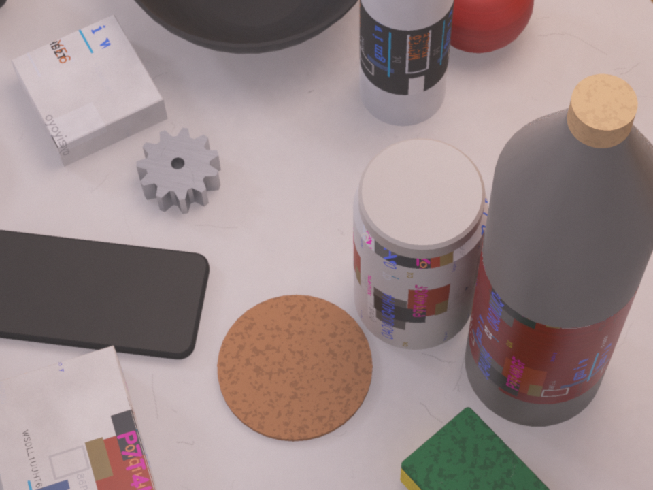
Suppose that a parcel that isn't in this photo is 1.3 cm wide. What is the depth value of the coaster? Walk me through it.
Actual span: about 9.8 cm
Edges: (217, 368), (372, 368)
Apparent span = 372 - 217 = 155 px
Focal length: about 1510 px
Depth = focal length * actual span / apparent span = 1510 * 9.8 / 155 = 95.5 cm
